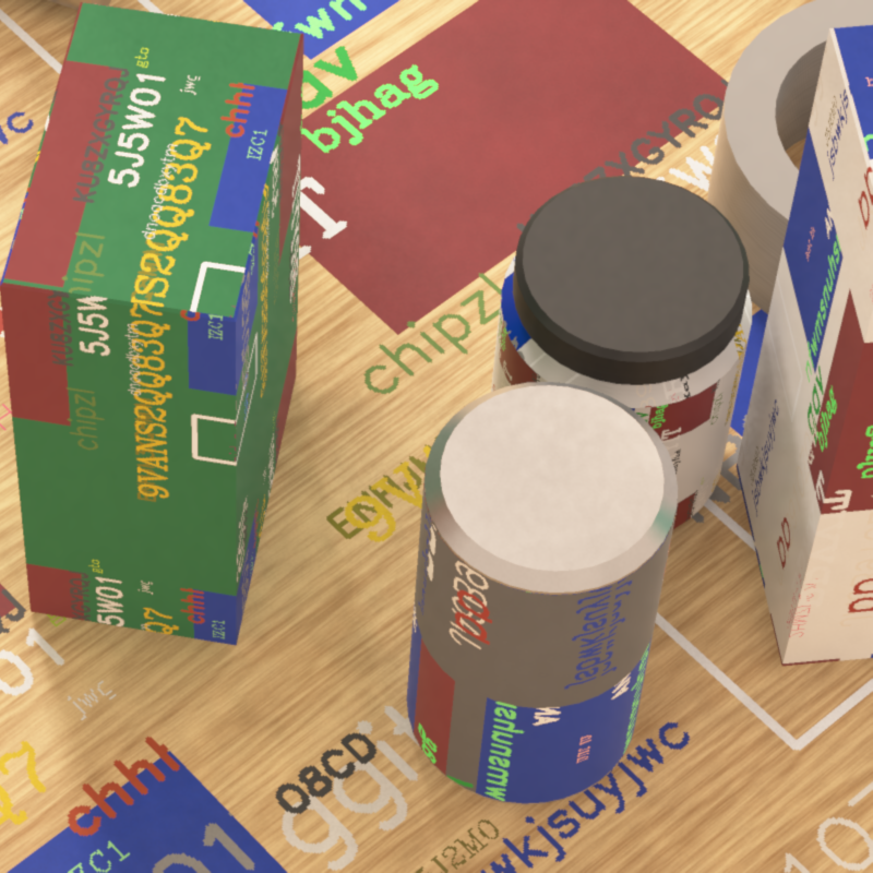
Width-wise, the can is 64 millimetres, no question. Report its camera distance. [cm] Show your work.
True size = 6.4 cm (as stated)
Edge pixels: (416, 583), (658, 603)
Apparent size = sqrt((658 - 416)**2 + (603 - 583)**2) = 243 px
Focal length ~ 3460 px
Depth = focal length * true size / apparent size = 3460 * 6.4 / 243 = 91.1 cm
